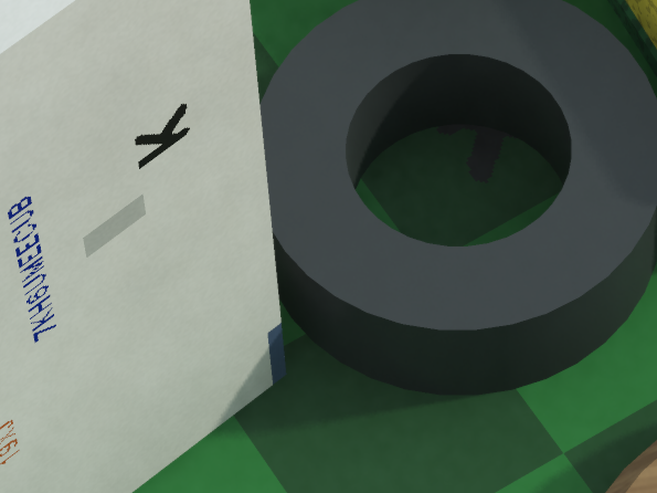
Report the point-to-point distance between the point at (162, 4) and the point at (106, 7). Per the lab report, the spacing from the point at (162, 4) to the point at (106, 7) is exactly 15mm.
15mm
